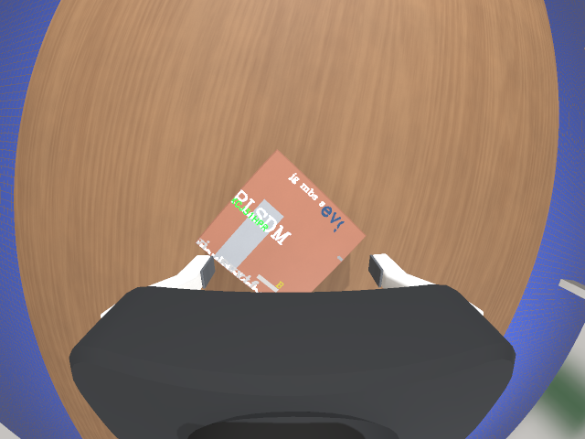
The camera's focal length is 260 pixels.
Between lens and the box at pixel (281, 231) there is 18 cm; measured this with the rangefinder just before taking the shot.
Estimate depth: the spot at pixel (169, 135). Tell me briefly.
19 cm.

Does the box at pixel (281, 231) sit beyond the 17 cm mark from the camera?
yes

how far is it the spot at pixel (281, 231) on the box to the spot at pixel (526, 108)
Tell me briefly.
36 cm

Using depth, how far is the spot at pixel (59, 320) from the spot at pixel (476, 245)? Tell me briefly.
It comes to 52 cm.

